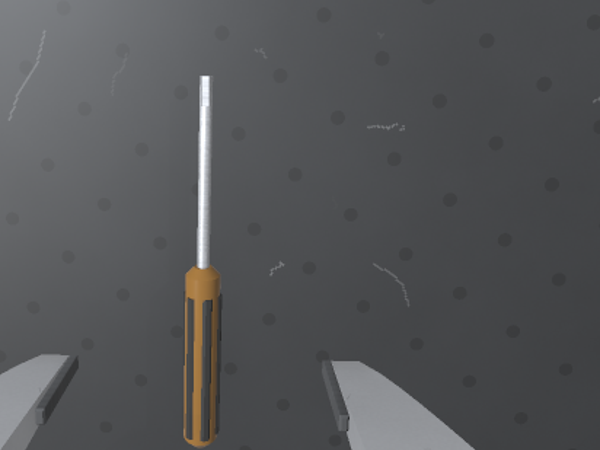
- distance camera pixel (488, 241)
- 19.5 cm
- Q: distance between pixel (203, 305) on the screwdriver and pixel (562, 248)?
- 12.8 cm
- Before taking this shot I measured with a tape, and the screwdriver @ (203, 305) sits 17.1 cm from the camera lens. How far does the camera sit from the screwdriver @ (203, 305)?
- 17.1 cm
